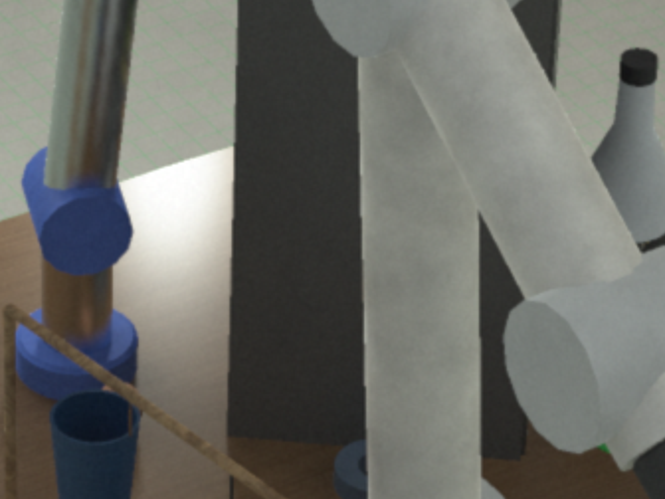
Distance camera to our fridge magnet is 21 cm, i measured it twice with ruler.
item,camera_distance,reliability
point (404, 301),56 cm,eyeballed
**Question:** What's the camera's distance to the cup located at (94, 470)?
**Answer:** 330 cm.

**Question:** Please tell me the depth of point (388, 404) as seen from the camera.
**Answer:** 325 cm.

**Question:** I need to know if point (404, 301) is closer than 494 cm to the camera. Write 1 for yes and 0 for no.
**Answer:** 1

